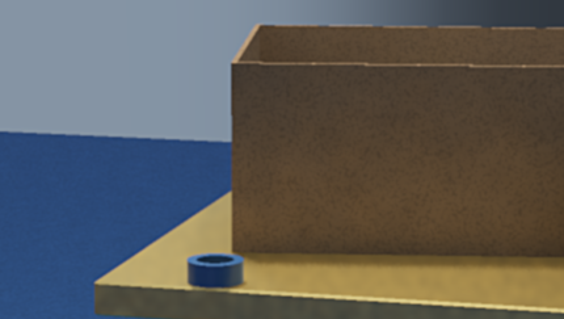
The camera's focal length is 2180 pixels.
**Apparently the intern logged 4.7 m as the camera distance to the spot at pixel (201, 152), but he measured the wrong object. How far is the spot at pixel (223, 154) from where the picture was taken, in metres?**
It's roughly 6.54 m from the lens.

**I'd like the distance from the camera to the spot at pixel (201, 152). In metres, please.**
Depth: 6.56 m.

